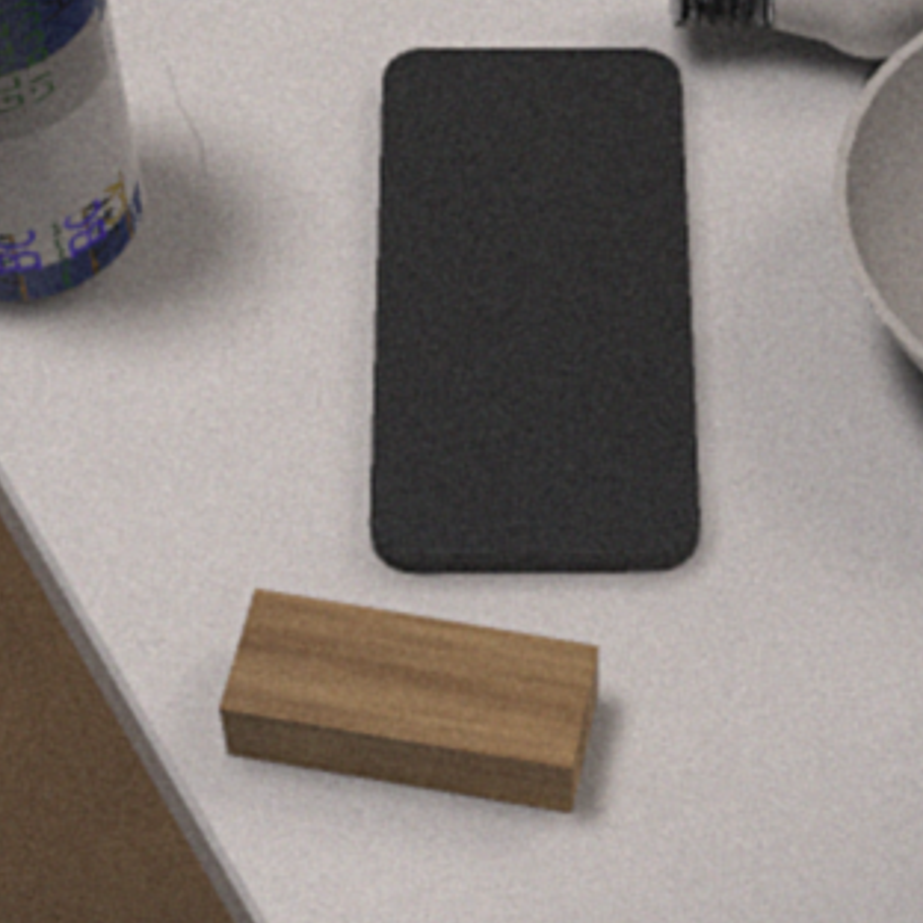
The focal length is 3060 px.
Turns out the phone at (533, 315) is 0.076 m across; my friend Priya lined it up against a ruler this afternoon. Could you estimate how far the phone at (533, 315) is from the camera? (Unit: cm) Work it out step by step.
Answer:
Real span ≈ 7.6 cm (given)
Endpoints: (377, 310), (690, 310)
Span in pixels = 690 - 377 = 313 px
Depth = focal length × real span / span in pixels = 3060 × 7.6 / 313 = 74.3 cm
